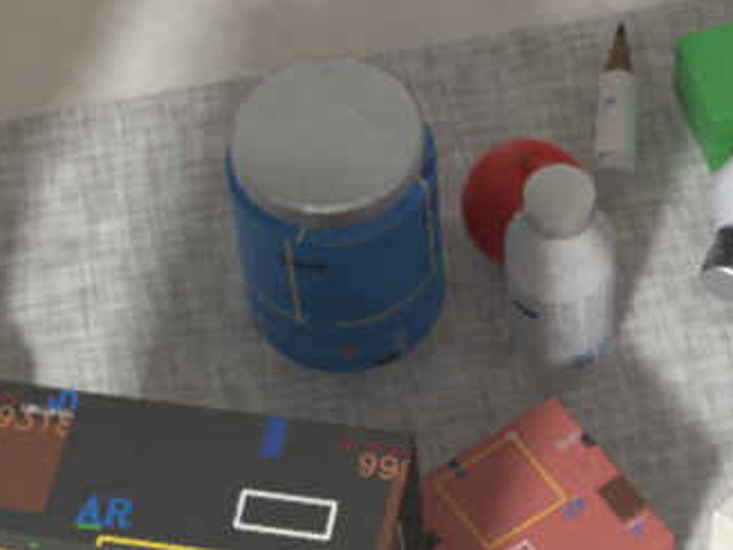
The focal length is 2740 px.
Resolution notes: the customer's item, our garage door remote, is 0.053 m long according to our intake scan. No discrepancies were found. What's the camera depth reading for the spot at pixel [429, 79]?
1.323 m

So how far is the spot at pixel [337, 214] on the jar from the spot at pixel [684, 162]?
0.226 m

